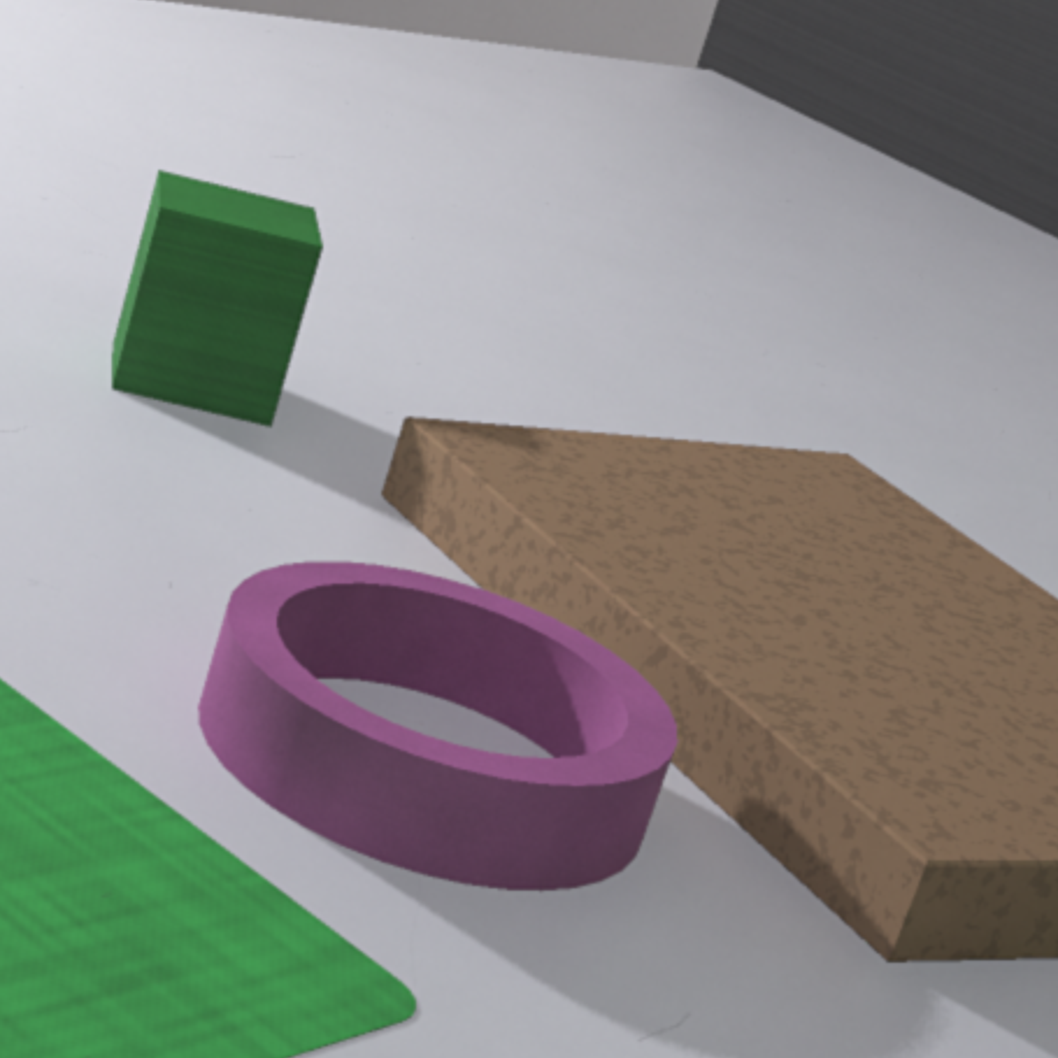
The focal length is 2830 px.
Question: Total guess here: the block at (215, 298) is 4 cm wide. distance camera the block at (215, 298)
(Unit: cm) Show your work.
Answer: Real size ≈ 4.7 cm
Edge pixels: (131, 278), (301, 320)
Size in pixels = √((301 − 131)² + (320 − 278)²) = 175 px
Distance = focal length × real size ÷ size in pixels = 2830 × 4.7 ÷ 175 = 76.0 cm
